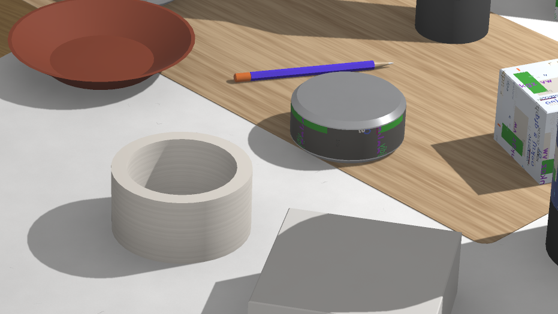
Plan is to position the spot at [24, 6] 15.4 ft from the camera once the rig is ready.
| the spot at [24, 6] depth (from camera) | 12.9 ft |
